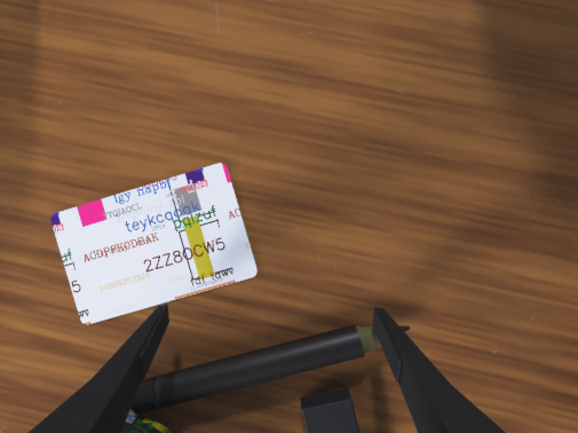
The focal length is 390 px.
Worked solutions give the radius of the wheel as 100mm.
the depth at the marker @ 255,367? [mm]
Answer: 162mm.
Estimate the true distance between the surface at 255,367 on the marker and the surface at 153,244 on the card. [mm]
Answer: 71mm.
